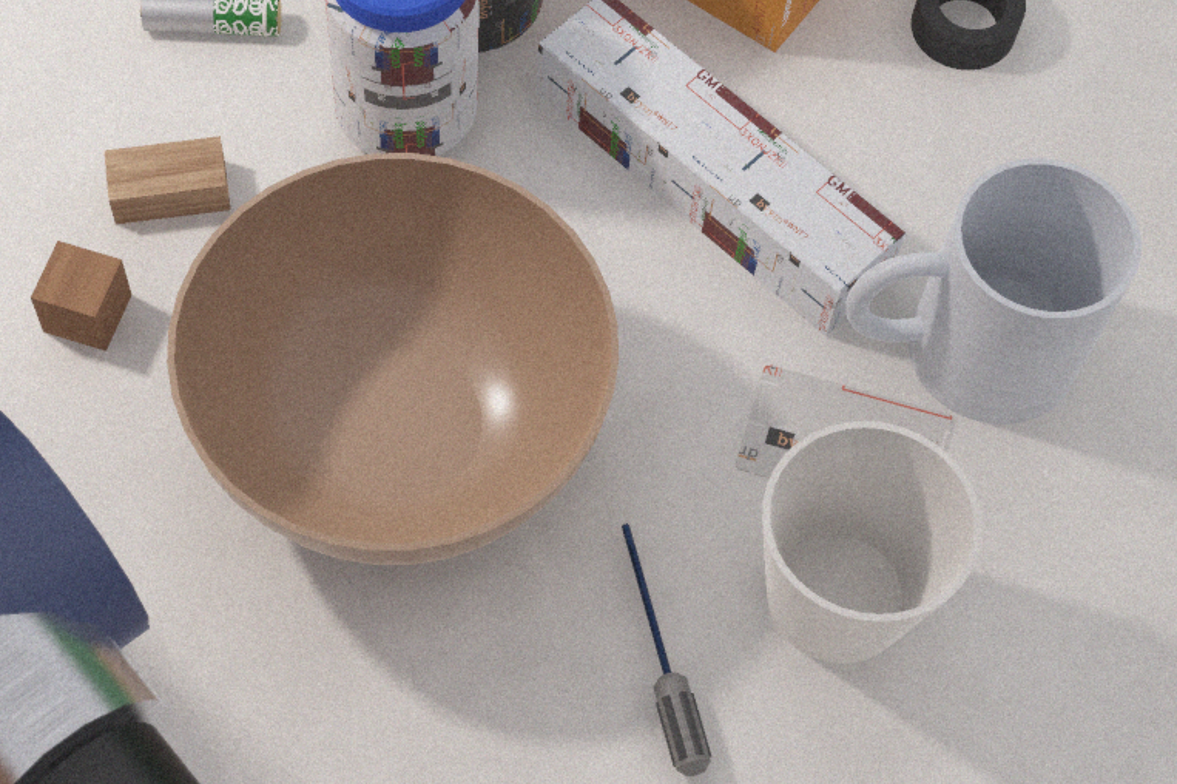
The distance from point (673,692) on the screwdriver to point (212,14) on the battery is 395 mm.
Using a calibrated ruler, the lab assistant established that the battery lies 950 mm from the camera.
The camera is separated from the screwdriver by 822 mm.
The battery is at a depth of 950 mm.
